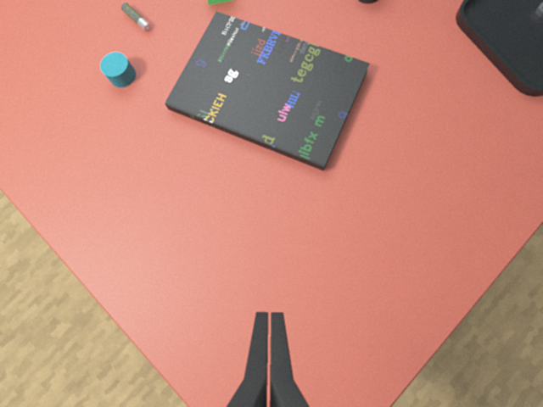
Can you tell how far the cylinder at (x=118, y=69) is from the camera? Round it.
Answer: About 16 inches.
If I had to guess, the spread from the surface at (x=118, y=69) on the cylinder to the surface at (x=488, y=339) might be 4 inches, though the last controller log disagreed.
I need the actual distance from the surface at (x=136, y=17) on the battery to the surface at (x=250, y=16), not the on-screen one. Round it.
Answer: About 5 inches.
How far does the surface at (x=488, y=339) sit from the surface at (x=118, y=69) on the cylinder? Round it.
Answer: About 41 inches.
